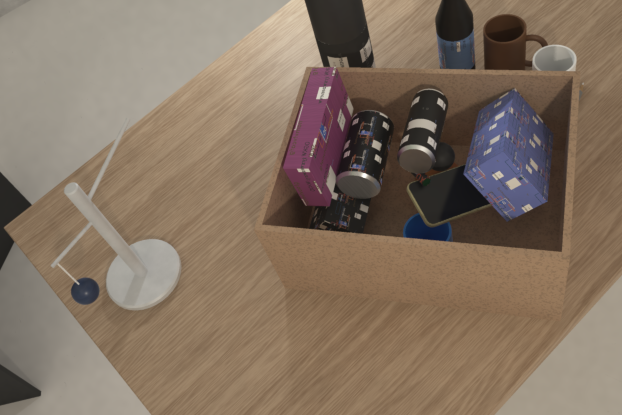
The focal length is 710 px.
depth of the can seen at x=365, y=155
101.6 centimetres
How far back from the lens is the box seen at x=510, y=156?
90.8 centimetres
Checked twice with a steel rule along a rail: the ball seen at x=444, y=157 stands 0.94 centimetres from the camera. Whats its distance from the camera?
About 102.7 centimetres, going by the photo. Is 0.94 centimetres a typo?
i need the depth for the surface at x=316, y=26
112.9 centimetres
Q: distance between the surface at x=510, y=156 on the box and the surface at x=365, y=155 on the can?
20.8 centimetres
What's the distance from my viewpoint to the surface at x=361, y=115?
106.1 centimetres
